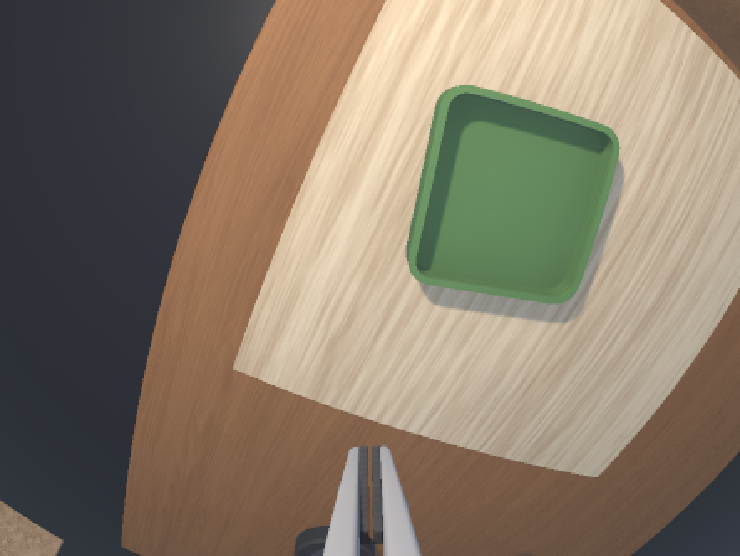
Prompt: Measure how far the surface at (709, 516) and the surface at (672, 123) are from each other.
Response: 263.6 cm

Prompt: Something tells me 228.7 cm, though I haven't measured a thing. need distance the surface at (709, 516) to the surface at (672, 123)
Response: 263.6 cm

